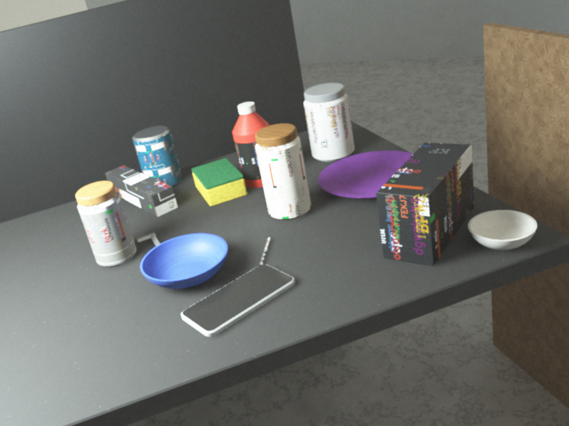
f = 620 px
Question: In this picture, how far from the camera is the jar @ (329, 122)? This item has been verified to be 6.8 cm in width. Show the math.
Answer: Actual span = 6.8 cm, as given
Endpoints: (307, 125), (350, 119)
Span in the image = √((350 − 307)² + (125 − 119)²) = 43 px
Distance from the camera = focal length × actual span / span in the image = 620 × 6.8 / 43 = 98.0 cm
